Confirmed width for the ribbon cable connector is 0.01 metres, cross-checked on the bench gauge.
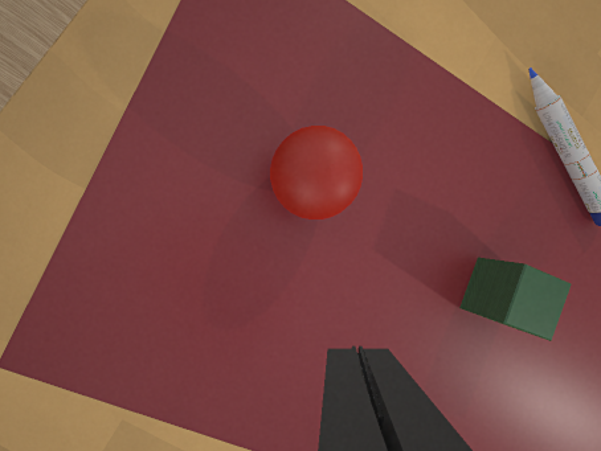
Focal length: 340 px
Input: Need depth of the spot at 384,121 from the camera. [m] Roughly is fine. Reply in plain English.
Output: Around 0.25 metres.
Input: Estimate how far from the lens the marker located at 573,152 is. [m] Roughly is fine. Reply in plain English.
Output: About 0.28 metres.
